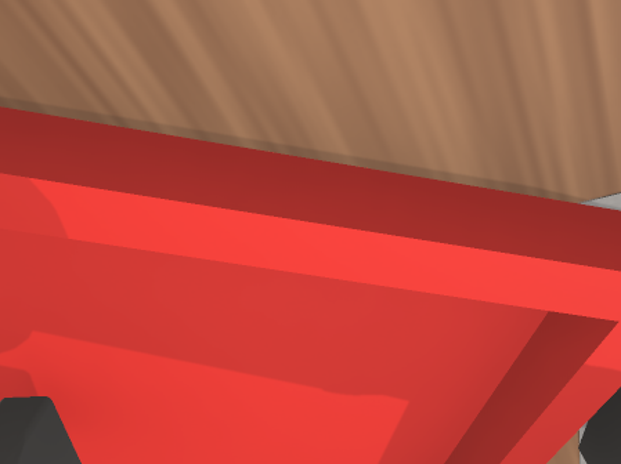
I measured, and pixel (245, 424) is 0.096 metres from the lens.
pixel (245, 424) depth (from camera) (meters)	0.096
